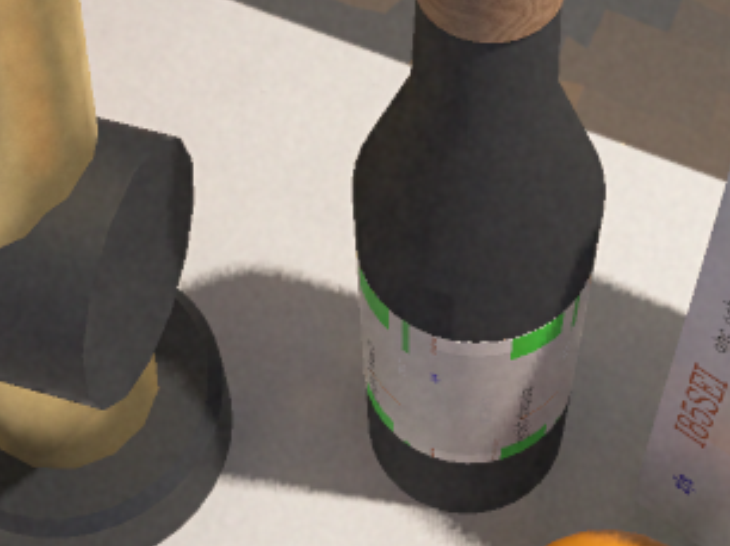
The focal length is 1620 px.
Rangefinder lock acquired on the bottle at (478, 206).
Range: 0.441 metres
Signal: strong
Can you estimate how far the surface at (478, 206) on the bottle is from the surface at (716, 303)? 0.08 metres
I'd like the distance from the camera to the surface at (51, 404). 0.536 metres
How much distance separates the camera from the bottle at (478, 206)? 0.441 metres
